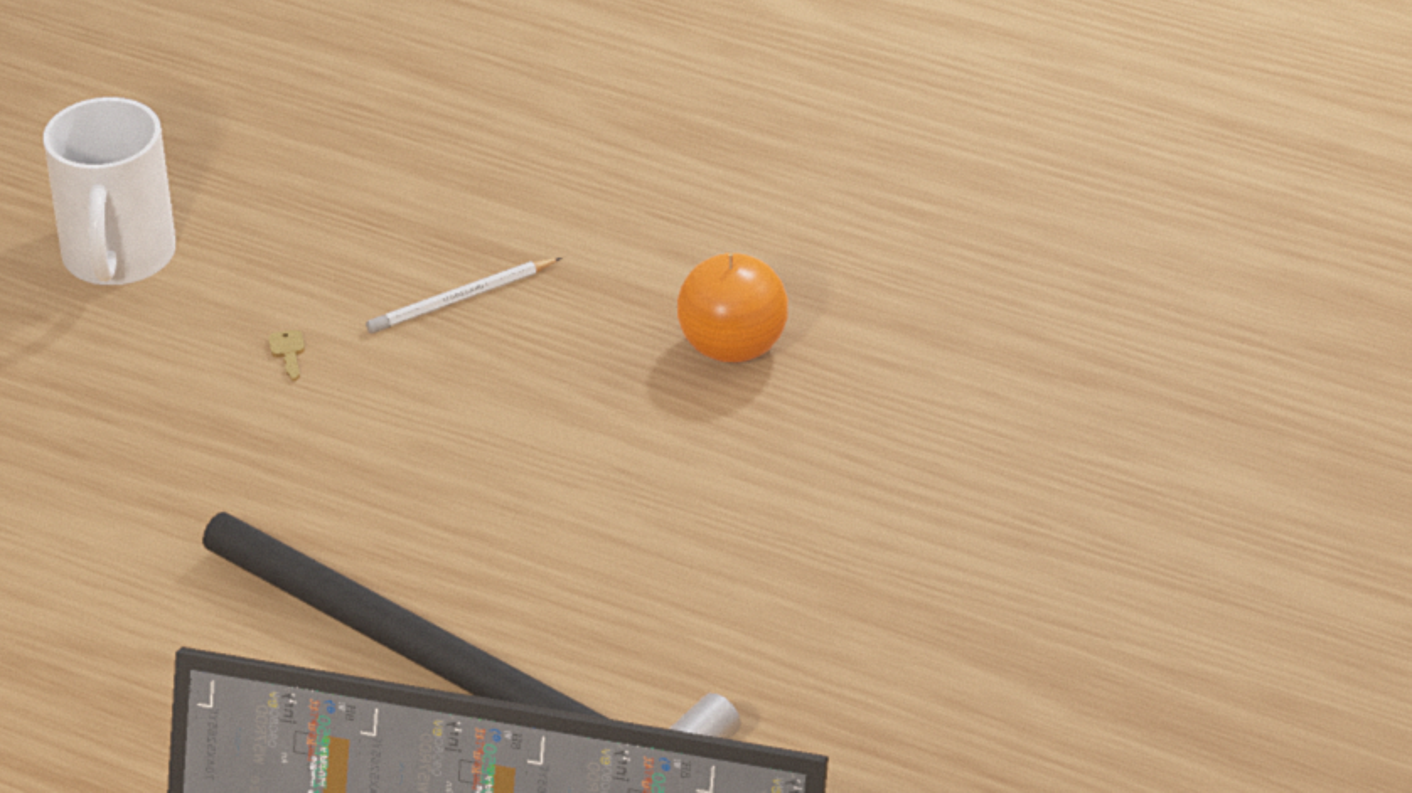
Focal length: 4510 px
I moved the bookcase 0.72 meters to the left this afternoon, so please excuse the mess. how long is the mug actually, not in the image ~0.12 meters
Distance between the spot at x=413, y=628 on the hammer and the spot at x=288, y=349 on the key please ~0.29 meters
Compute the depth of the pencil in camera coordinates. ~2.78 meters
